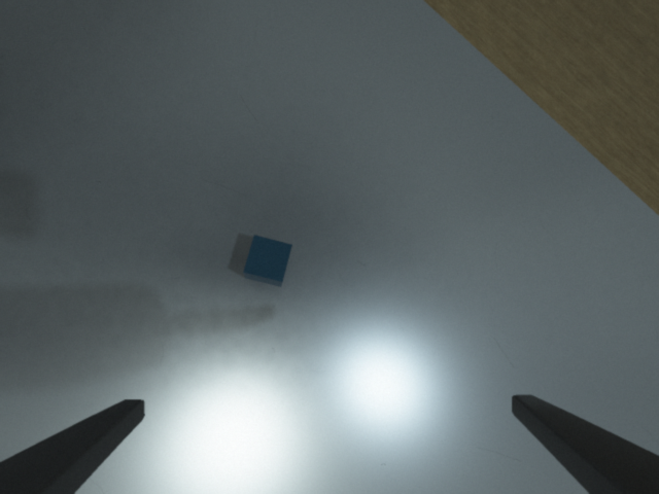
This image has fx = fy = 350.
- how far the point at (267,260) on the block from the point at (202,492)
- Close to 15cm.
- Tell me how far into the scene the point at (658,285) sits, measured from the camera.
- That's 32cm.
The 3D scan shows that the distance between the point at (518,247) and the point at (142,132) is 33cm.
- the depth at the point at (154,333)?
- That's 25cm.
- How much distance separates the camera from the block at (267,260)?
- 24cm.
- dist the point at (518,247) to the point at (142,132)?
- I'll go with the given 33cm.
